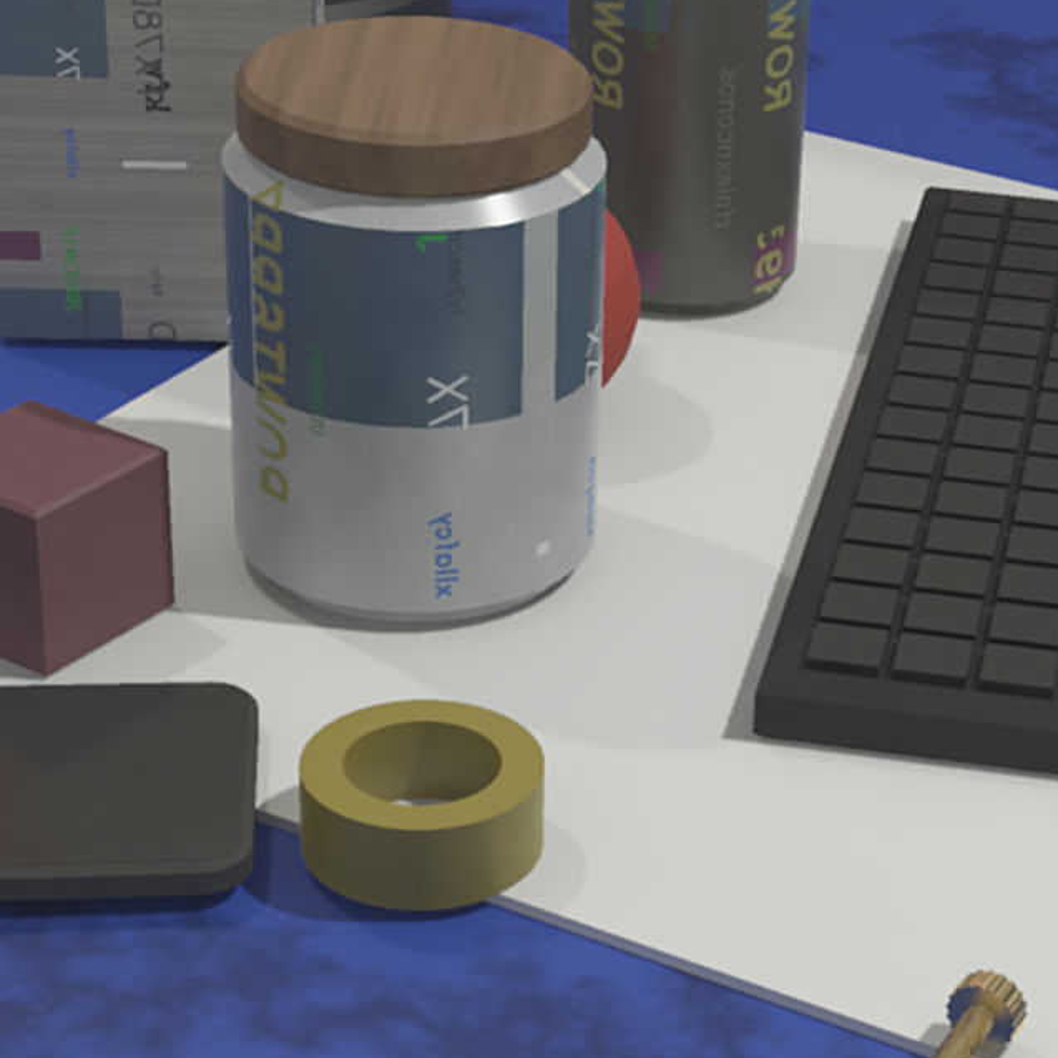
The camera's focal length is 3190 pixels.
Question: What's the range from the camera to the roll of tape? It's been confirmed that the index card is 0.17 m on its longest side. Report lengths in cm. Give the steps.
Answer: Real size: about 4.8 cm
Edge pixels: (299, 804), (543, 804)
Apparent size = 543 - 299 = 244 px
Distance = focal length * real size / apparent size = 3190 * 4.8 / 244 = 62.8 cm
